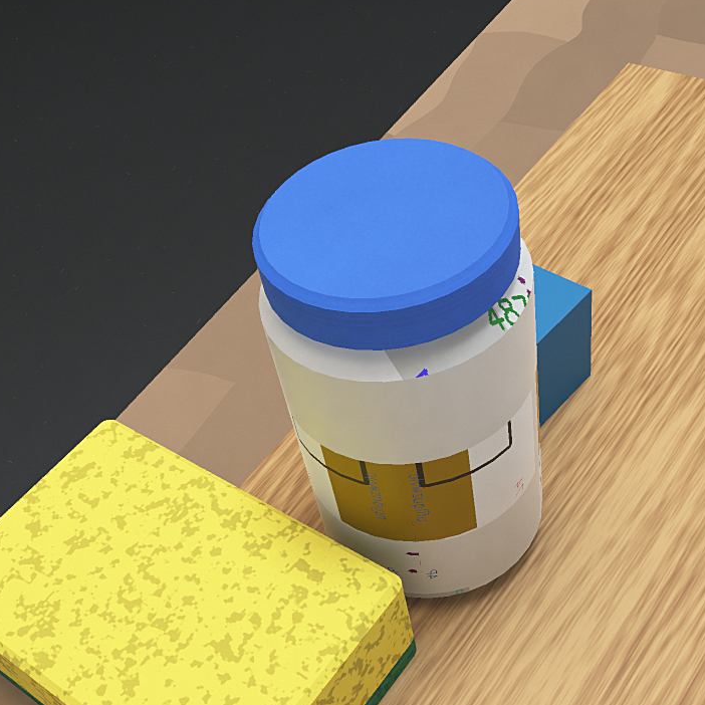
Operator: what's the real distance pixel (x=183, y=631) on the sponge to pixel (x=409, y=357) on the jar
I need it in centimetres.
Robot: Approximately 9.2 centimetres
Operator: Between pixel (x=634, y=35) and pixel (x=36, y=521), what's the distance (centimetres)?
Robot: Approximately 34.2 centimetres
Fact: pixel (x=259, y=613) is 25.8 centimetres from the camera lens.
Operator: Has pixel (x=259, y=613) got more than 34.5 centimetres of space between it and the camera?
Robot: No
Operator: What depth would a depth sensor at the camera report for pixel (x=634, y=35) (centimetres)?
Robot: Approximately 48.1 centimetres
